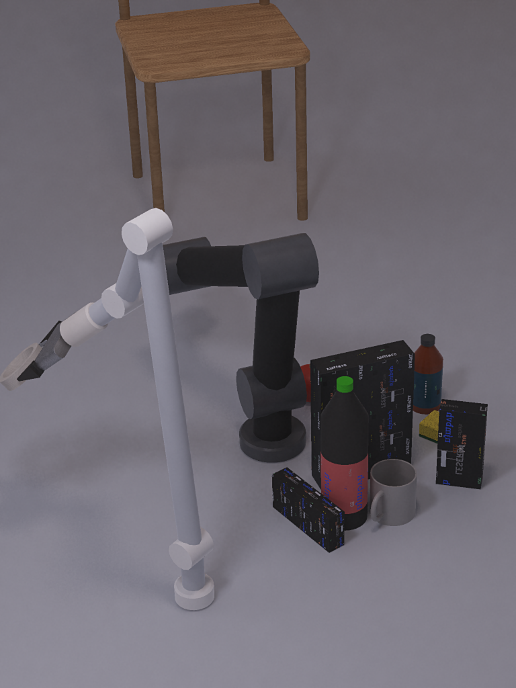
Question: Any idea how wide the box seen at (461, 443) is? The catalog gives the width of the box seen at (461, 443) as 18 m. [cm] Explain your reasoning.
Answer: 18 m can't be right, so I'll go by the picture.
Distance from the camera ≈ 275.1 cm
Edge pixels: (437, 442), (484, 445)
Apparent span = √((484 − 437)² + (445 − 442)²) = 47 px
Focal length ≈ 1430 px
Actual span = distance from the camera × apparent span / focal length = 275.1 × 47 / 1430 = 9.0 cm
